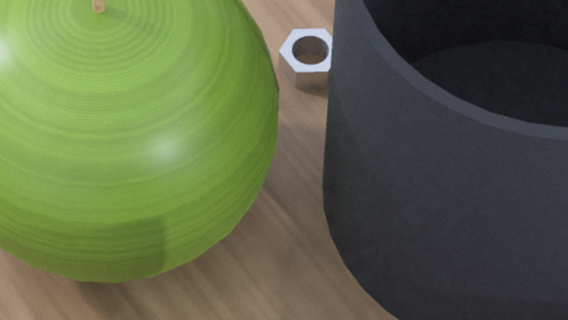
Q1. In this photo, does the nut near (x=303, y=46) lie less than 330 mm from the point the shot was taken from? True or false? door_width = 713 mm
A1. false

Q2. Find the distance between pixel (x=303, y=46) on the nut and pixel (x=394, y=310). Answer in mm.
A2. 75

